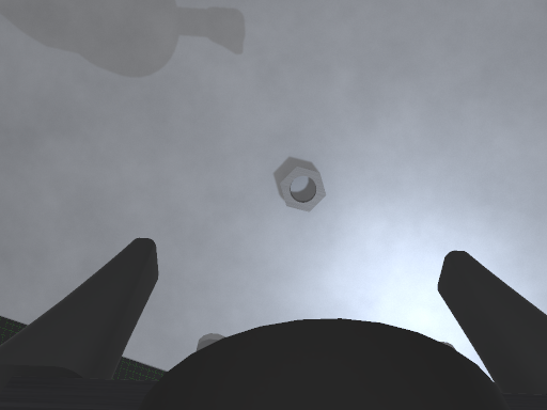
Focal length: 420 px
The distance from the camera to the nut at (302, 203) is 12.9 in.
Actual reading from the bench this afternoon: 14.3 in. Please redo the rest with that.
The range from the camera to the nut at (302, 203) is 14.3 in.
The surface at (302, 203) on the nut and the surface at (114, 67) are 8.3 in apart.
